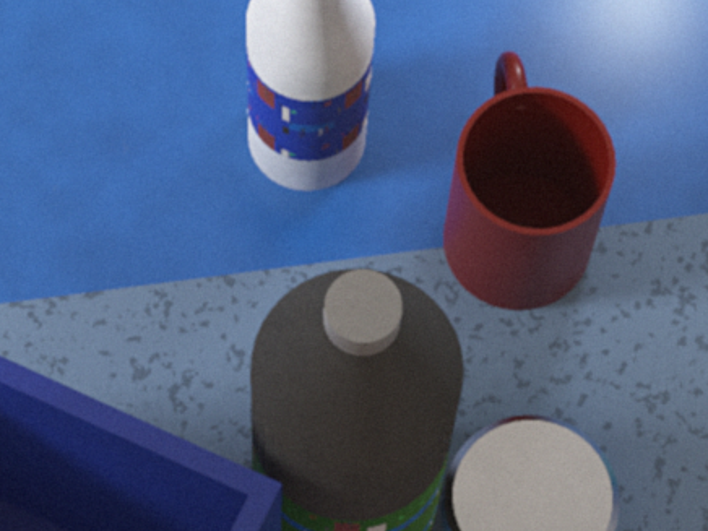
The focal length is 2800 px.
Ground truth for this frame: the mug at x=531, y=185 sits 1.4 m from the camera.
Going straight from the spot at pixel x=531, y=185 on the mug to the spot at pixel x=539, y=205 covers 0.011 m.
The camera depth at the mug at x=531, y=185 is 1.4 m.
